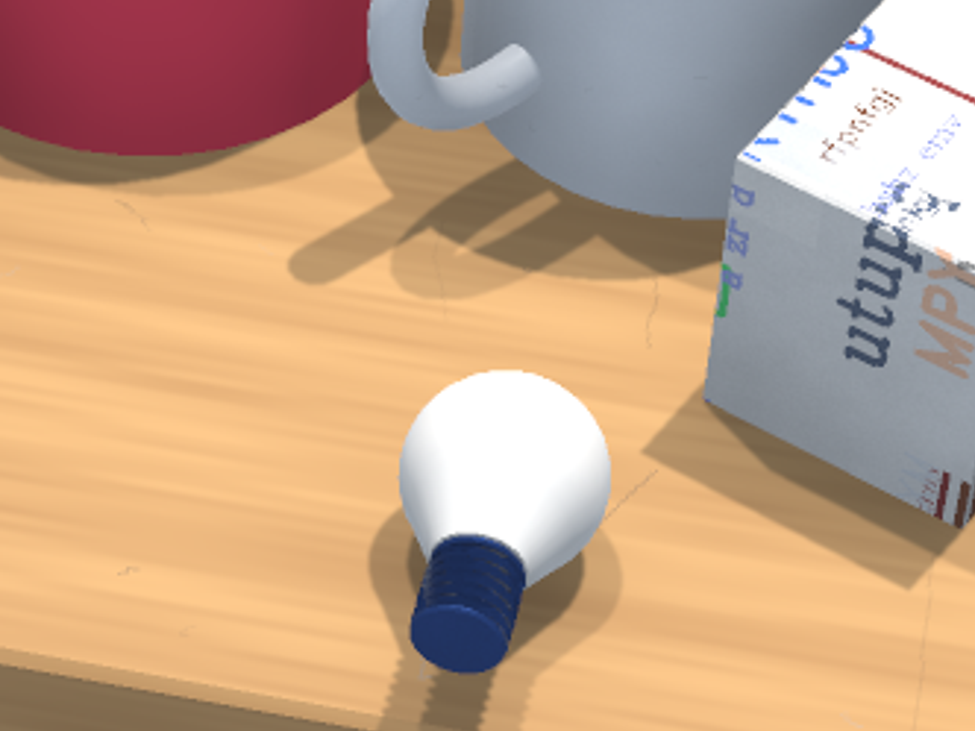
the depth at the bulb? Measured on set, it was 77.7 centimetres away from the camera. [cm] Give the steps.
Depth = 77.7 cm (given)
Answer: 77.7 cm
